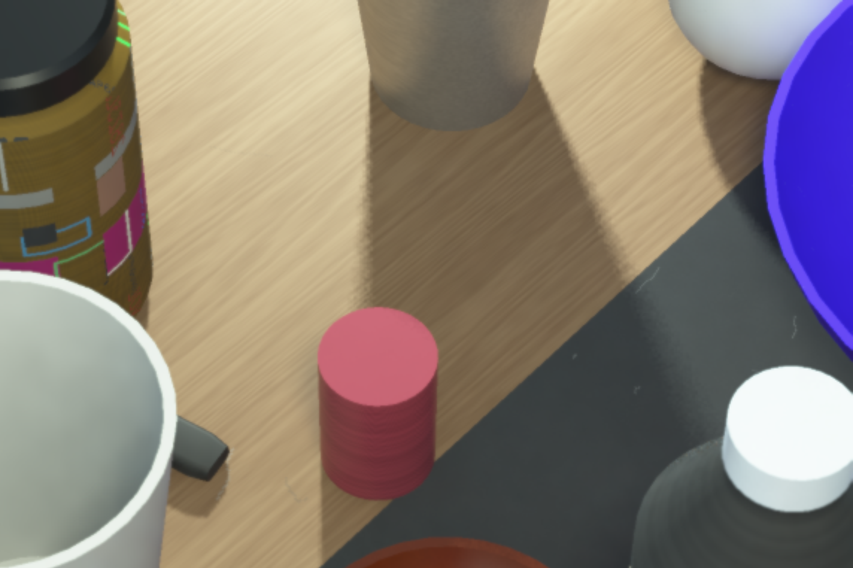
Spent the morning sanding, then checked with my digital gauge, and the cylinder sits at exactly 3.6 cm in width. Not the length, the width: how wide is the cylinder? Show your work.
Actual span = 3.6 cm (your figure)
So the width is 3.6 cm.
